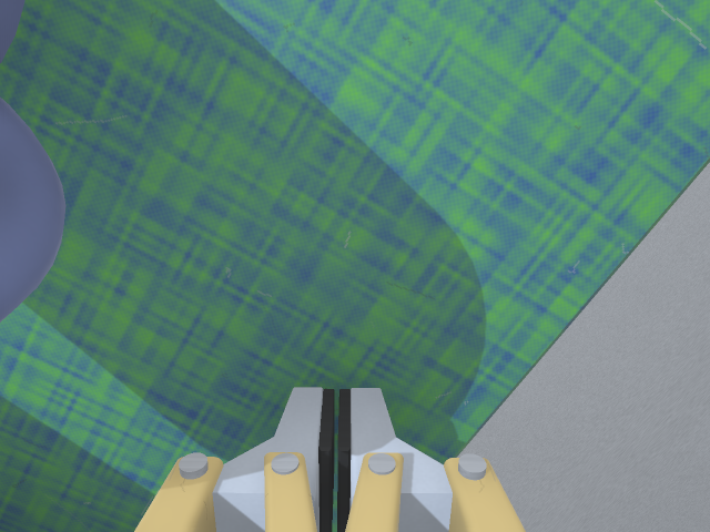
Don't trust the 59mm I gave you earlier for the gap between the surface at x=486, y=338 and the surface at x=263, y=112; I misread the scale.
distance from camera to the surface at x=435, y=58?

about 91mm

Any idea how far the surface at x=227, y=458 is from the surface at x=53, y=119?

about 81mm

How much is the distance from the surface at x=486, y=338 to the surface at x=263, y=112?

about 65mm

